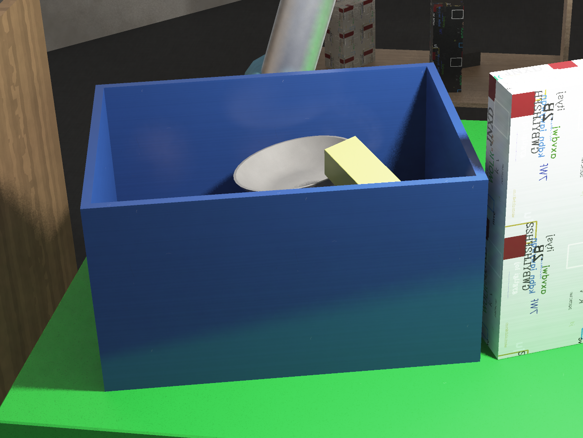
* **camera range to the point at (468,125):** 1.9 metres
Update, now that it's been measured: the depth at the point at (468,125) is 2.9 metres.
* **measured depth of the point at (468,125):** 2.9 metres
